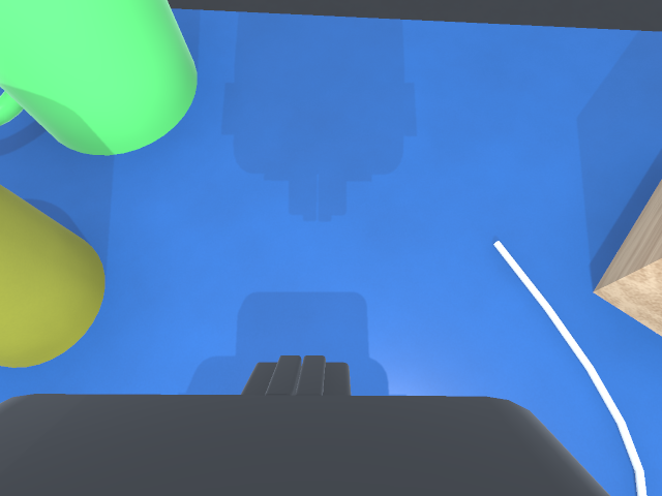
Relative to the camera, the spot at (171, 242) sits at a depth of 21.3 cm.
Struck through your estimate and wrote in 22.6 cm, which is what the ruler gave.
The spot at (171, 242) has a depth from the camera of 22.6 cm.
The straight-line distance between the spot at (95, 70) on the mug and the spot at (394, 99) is 15.3 cm.
